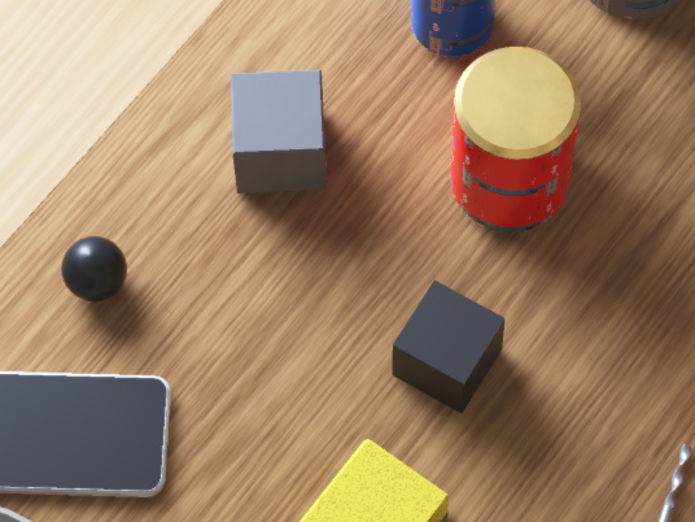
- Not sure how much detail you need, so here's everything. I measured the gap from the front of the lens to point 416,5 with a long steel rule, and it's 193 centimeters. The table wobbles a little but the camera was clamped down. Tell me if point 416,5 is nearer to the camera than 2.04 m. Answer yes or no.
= yes
